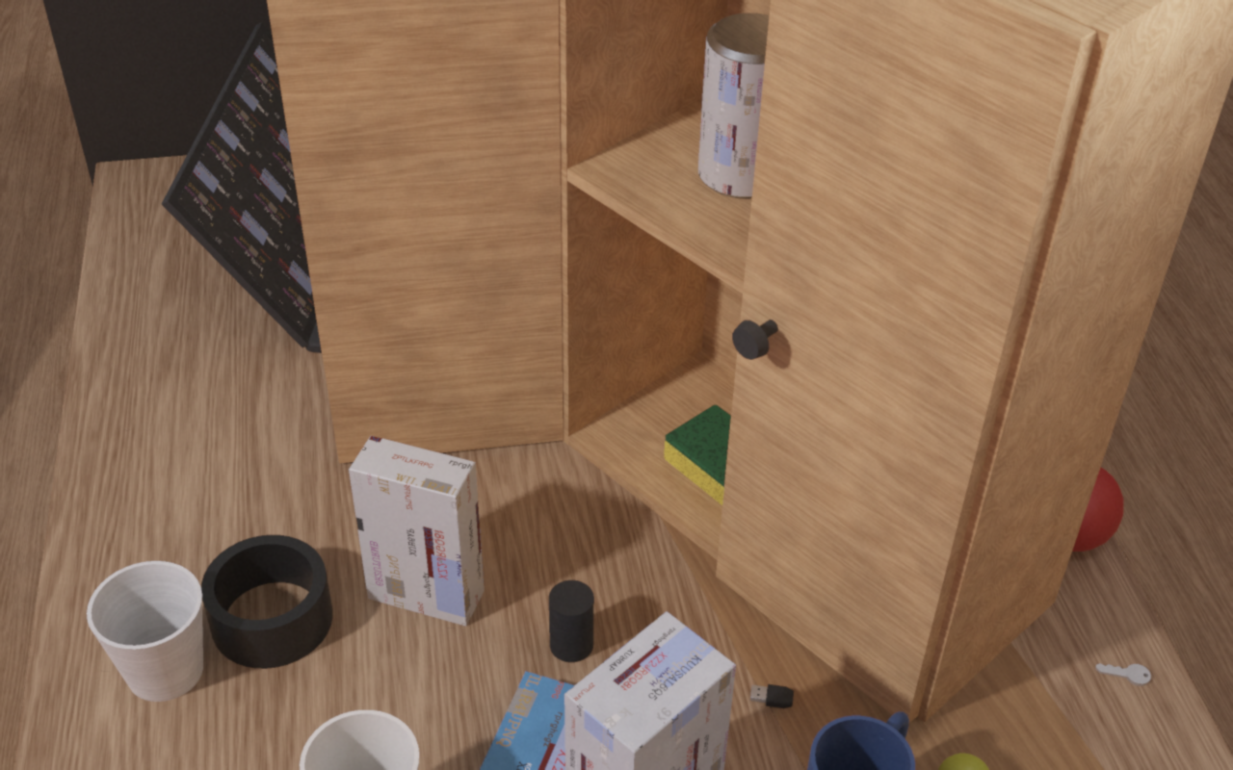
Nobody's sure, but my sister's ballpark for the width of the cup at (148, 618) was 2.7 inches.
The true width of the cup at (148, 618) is 3.1 inches.
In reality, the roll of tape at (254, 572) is 3.6 inches wide.
